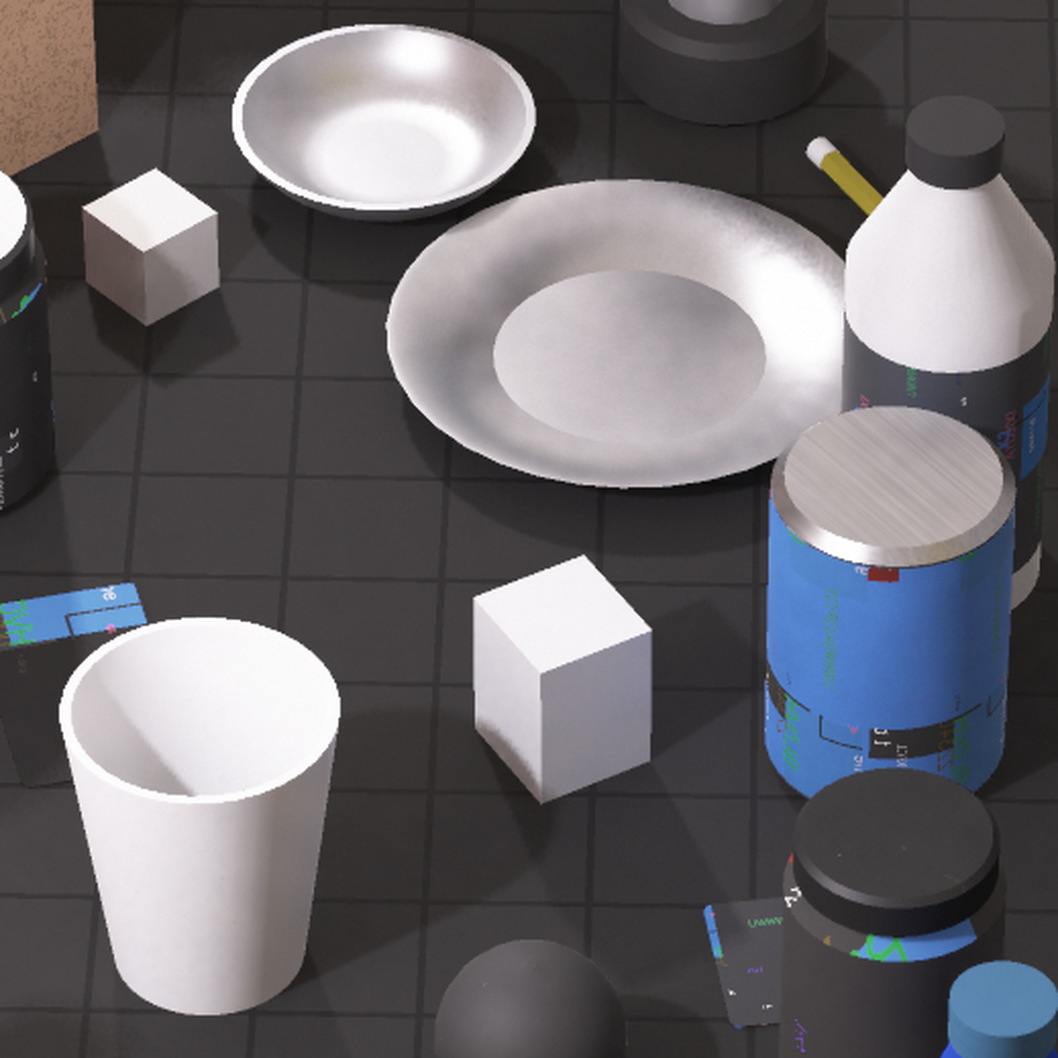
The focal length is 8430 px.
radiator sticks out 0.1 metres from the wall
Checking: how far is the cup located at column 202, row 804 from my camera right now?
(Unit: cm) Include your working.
Real span ~ 7.2 cm
Endpoints: (78, 797), (320, 833)
Span in the image = sqrt((320 - 78)**2 + (833 - 797)**2) = 245 px
Distance = focal length * real span / span in the image = 8430 * 7.2 / 245 = 247.7 cm
